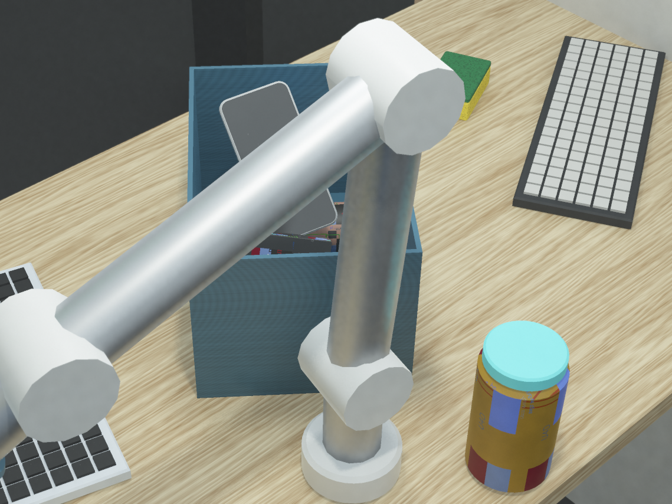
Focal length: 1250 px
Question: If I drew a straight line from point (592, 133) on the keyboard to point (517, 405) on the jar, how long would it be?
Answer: roughly 552 millimetres

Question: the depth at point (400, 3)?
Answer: roughly 3503 millimetres

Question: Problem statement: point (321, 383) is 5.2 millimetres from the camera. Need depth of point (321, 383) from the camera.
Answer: I think there's been a mix-up: it looks like 1003 millimetres, not 5.2 millimetres.

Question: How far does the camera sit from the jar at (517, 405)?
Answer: roughly 1002 millimetres

